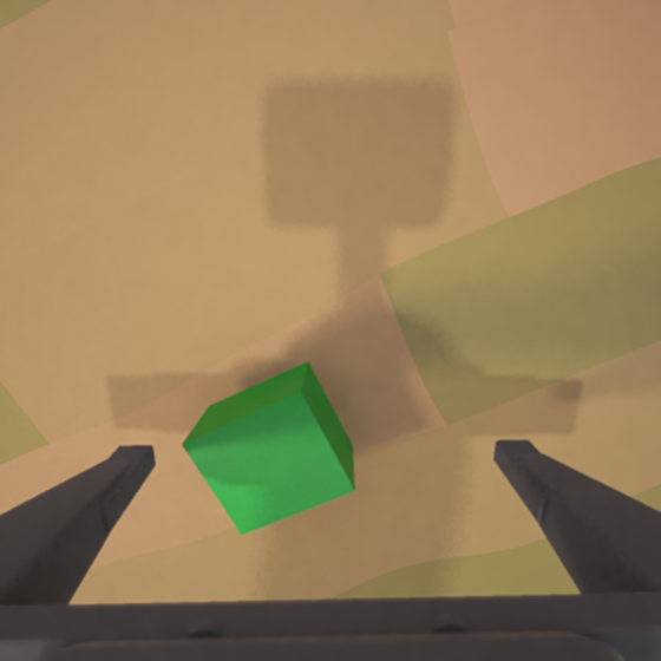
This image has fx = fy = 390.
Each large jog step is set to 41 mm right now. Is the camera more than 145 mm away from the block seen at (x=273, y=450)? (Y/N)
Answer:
N
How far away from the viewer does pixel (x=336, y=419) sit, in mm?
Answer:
139 mm
